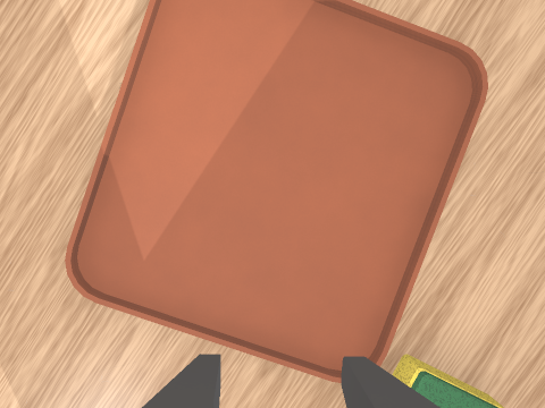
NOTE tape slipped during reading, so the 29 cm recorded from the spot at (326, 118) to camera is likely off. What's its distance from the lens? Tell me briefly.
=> 22 cm from the camera.
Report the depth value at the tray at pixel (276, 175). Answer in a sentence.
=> I'd estimate 22 cm.
